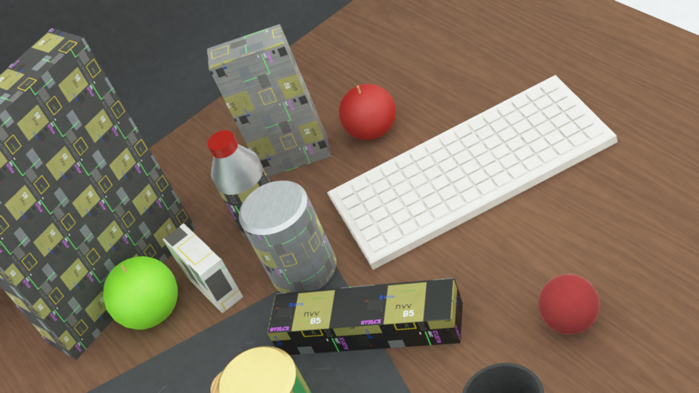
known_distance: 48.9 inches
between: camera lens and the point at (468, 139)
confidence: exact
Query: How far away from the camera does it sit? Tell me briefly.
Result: 48.9 inches, as you mentioned.
